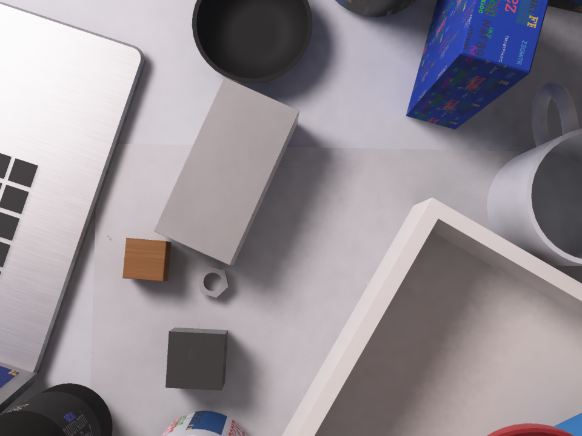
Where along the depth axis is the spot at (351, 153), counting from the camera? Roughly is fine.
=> 62cm.
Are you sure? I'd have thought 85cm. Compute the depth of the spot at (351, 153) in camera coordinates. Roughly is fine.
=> 62cm.
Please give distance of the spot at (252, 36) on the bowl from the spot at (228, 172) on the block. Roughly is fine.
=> 11cm.
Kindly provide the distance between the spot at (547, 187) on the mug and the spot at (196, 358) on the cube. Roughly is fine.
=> 27cm.
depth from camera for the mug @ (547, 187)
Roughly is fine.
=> 62cm.
